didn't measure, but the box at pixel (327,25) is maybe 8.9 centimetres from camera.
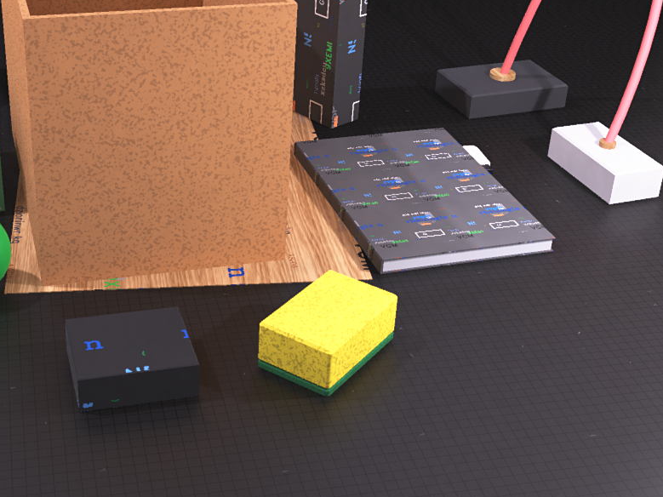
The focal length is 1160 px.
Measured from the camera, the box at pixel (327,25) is 115.4 centimetres away.
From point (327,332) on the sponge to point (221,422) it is 9.7 centimetres.
